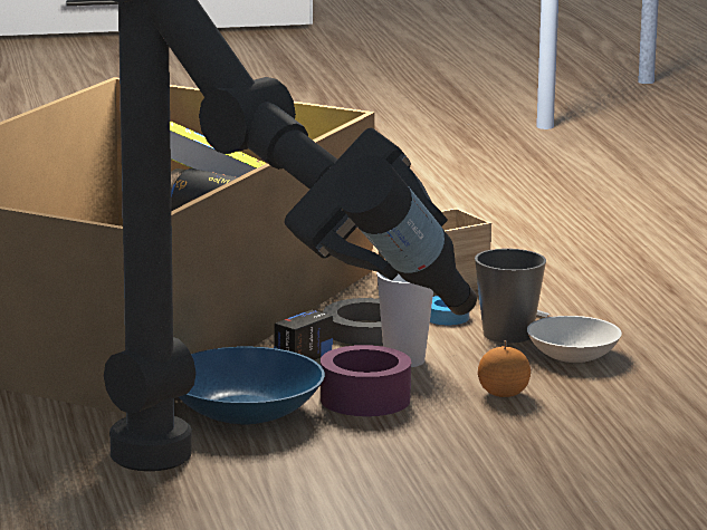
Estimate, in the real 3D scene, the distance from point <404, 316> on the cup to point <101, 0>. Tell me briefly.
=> Roughly 1.8 m.
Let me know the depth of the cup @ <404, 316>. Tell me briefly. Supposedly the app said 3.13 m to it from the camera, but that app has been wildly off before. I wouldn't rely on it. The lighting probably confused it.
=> Roughly 2.85 m.
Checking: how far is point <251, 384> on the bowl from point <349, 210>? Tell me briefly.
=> Roughly 0.65 m.
